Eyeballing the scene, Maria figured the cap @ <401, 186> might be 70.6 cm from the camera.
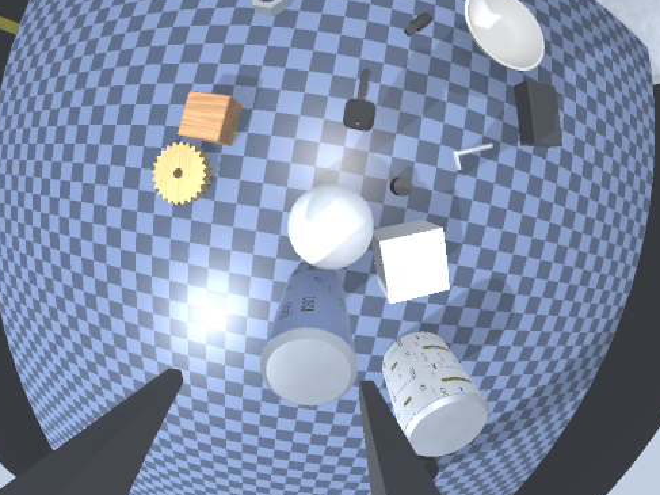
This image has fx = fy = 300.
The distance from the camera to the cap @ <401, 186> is 24.3 cm.
